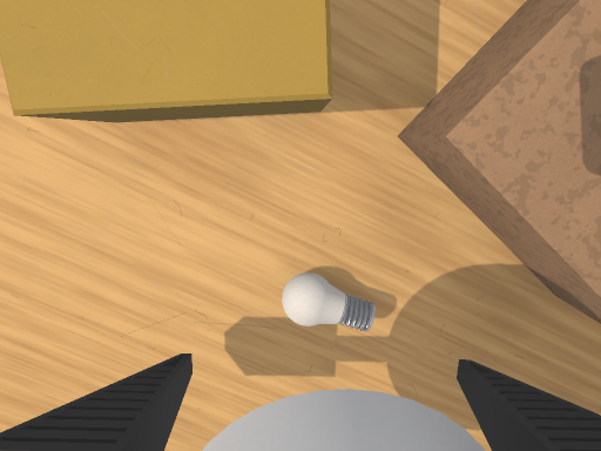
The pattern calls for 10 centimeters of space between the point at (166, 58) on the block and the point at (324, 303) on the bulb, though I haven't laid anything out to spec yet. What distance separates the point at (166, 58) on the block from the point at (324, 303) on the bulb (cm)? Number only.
9
